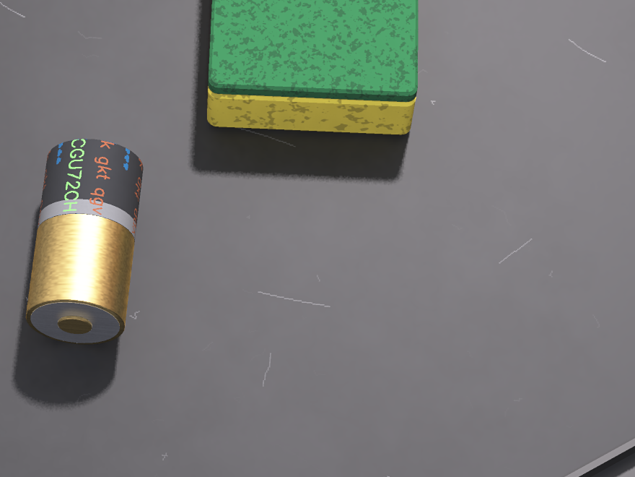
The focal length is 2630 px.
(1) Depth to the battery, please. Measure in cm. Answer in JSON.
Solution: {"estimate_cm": 86.2}
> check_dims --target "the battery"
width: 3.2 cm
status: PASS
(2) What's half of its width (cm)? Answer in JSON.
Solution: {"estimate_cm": 1.6}
